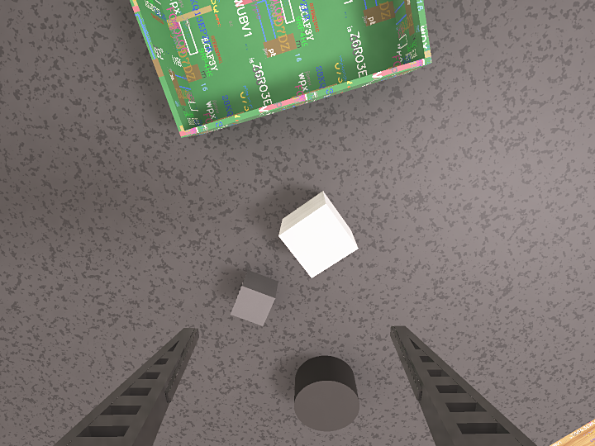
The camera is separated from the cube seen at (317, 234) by 19 centimetres.
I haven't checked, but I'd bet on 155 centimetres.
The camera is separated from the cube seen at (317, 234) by 19 centimetres.
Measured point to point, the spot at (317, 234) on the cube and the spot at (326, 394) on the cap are 12 centimetres apart.
